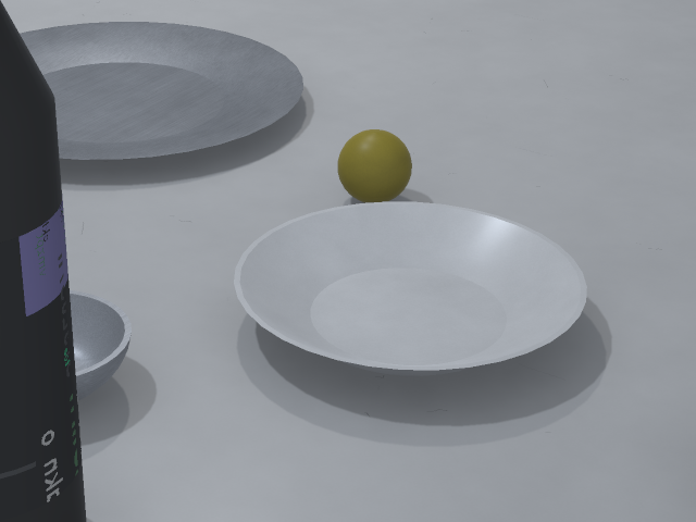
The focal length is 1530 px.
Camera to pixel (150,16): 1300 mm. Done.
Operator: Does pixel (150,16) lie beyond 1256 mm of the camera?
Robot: yes
